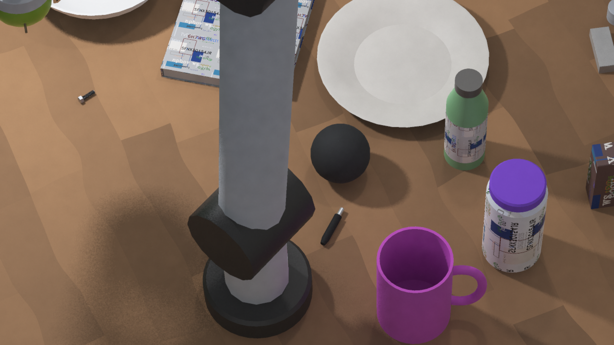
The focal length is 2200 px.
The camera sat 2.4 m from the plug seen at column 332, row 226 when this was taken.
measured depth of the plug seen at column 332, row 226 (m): 2.4
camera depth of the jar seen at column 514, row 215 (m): 2.3
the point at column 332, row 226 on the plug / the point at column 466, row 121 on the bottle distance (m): 0.2
